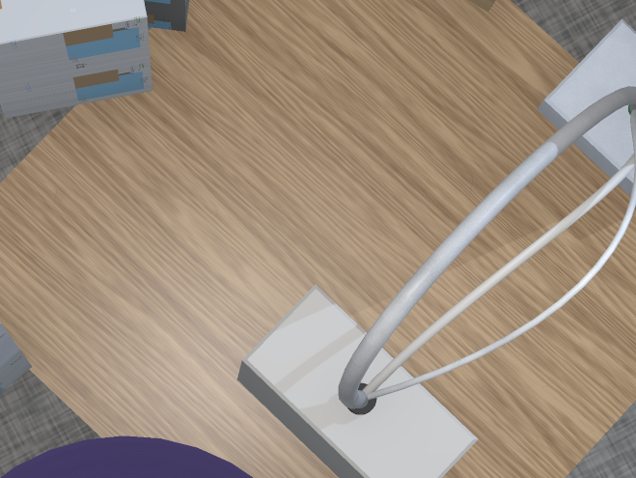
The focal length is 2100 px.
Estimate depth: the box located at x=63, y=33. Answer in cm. 112.9 centimeters.
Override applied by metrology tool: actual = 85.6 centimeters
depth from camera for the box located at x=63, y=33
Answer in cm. 85.6 centimeters.
